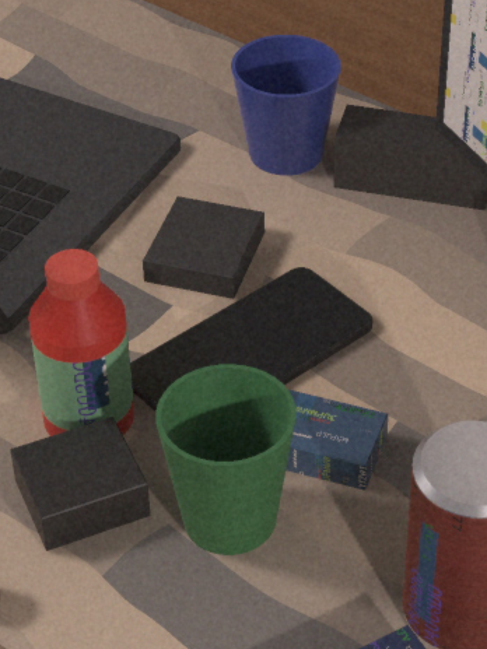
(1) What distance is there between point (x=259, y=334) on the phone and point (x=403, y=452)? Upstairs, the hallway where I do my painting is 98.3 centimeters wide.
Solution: 13 centimeters
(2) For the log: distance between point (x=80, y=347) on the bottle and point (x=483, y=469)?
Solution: 25.5 centimeters
